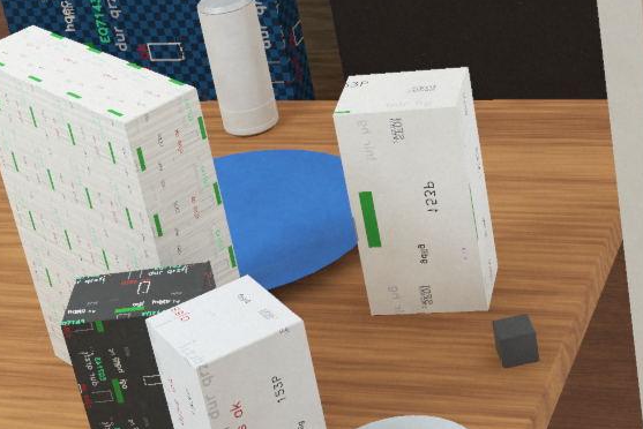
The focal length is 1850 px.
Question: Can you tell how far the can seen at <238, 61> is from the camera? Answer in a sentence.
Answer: In camera coordinates, the can seen at <238, 61> has a depth of 67.1 inches.

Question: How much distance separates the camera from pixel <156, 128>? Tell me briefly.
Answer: The distance between the lens and pixel <156, 128> is 47.4 inches.

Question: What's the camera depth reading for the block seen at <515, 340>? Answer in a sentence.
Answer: Relative to the camera, the block seen at <515, 340> sits at a depth of 52.2 inches.

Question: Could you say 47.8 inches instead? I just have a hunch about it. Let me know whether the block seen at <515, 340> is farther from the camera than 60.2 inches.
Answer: No.

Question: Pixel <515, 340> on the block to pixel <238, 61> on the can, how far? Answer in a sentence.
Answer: Measured in 3D, the distance from pixel <515, 340> on the block to pixel <238, 61> on the can is 19.4 inches.

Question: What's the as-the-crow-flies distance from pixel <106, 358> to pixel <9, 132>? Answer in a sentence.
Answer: A string stretched from pixel <106, 358> to pixel <9, 132> would measure 9.1 inches.

